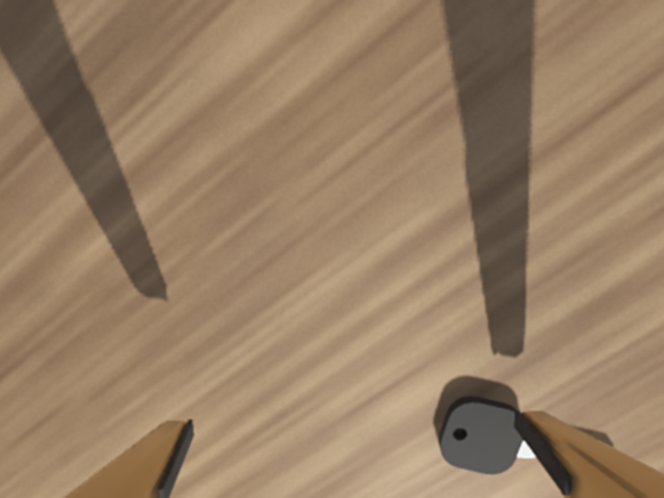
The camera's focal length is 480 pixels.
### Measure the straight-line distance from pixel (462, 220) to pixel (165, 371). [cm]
9.2 cm.

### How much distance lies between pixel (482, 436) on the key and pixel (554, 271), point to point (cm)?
4.9 cm.

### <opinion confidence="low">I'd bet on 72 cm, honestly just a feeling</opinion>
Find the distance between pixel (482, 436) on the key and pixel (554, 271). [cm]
4.9 cm.

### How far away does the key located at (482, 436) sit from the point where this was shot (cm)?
13.3 cm.

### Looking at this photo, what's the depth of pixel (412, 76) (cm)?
11.3 cm.

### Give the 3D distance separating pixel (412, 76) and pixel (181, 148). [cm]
5.9 cm.

